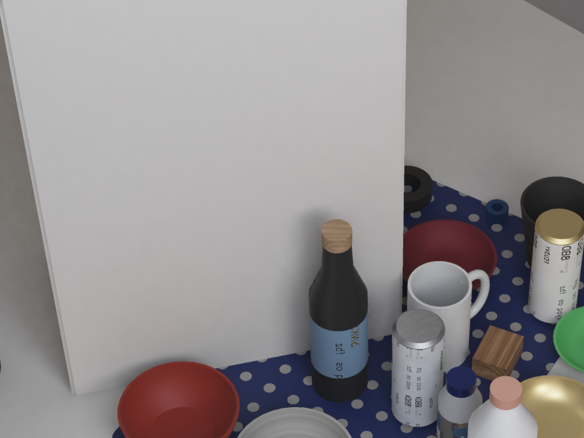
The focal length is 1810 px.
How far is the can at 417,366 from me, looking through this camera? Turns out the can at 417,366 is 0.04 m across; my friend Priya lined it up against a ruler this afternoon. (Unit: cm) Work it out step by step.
Actual span = 4.0 cm (your figure)
Edges: (392, 367), (443, 368)
Span in the image = sqrt((443 - 392)**2 + (368 - 367)**2) = 51 px
Distance from the camera = focal length * actual span / span in the image = 1810 * 4.0 / 51 = 142.0 cm
